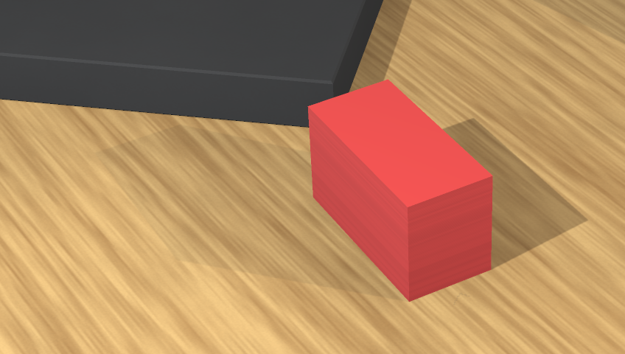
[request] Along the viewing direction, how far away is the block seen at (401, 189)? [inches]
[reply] 20.7
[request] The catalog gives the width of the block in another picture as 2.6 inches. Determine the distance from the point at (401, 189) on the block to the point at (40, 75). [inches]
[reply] 6.6
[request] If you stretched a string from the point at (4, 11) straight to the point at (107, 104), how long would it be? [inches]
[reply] 2.3
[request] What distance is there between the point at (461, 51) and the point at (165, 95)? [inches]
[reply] 4.5
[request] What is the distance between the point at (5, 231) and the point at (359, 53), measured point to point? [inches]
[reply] 6
